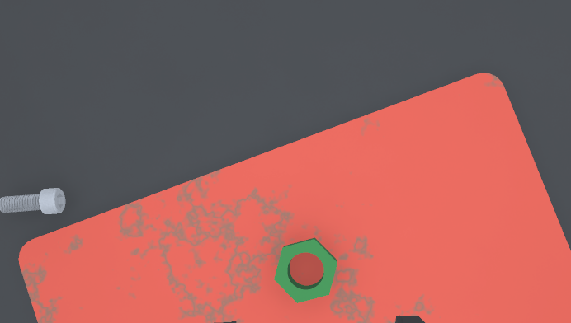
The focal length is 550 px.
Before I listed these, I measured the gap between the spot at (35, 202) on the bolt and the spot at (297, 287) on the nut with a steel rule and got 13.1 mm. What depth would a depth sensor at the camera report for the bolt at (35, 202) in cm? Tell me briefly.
26.6 centimetres, roughly.
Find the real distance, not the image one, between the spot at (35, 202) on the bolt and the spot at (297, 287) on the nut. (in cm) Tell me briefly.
13.1 mm can't be right. It looks like about 13.1 centimetres.
